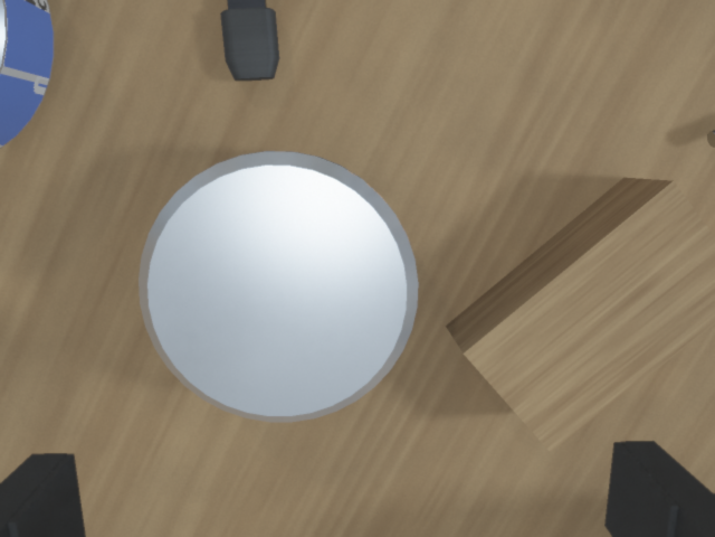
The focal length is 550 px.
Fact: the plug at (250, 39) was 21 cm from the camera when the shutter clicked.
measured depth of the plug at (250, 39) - 21 cm
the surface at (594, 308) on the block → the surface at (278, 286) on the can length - 12 cm
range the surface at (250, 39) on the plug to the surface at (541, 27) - 11.6 cm
